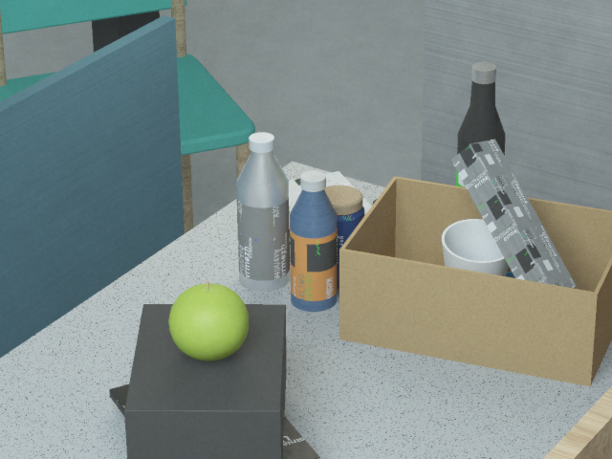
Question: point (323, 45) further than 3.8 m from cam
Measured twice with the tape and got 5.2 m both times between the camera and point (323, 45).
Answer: Yes

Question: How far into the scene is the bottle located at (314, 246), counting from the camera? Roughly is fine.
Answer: 2.3 m

